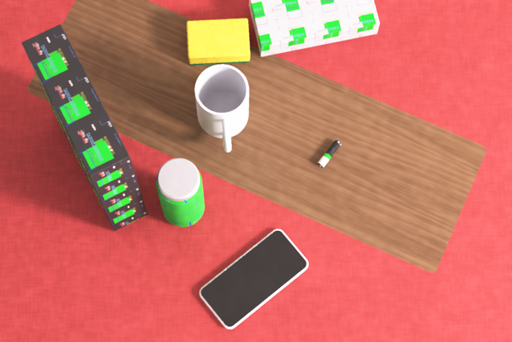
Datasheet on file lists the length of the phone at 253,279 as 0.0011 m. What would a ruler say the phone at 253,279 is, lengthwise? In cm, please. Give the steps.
0.0011 m can't be right, so I'll go by the picture.
Depth ≈ 163.3 cm
Endpoints: (212, 311), (294, 245)
Span in the image = √((294 - 212)² + (311 - 245)²) = 105 px
Focal length ≈ 1170 px
Physical span = depth × span in the image / focal length = 163.3 × 105 / 1170 = 14.7 cm
